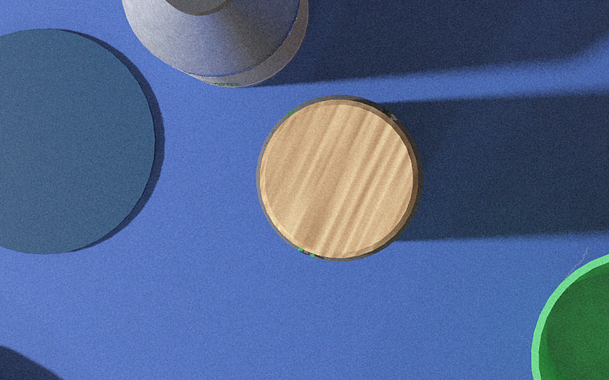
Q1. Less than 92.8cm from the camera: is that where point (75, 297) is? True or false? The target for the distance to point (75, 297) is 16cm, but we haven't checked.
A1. true

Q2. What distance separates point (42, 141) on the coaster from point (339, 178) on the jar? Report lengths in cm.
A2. 19.9

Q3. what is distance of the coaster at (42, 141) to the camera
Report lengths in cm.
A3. 74.2

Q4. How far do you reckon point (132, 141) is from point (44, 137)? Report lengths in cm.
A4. 4

